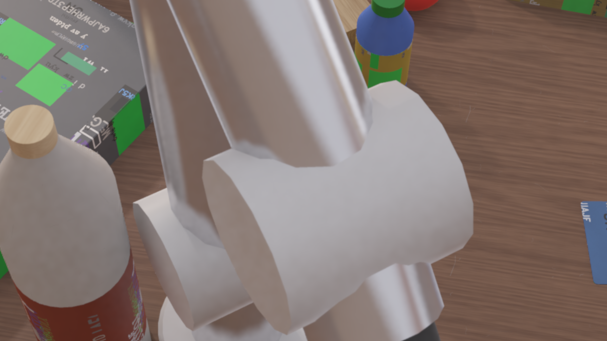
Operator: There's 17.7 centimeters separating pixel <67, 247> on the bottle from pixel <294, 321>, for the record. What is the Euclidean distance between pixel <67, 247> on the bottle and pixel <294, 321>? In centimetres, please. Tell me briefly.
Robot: 17.7 centimeters, going by the figure you gave.
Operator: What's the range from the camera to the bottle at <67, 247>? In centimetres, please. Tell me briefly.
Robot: 56.5 centimeters.
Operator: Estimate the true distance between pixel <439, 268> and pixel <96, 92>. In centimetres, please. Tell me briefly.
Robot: Straight line: 27.1 centimeters.
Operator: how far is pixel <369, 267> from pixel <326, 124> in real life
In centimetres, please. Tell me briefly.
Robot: 5.9 centimeters
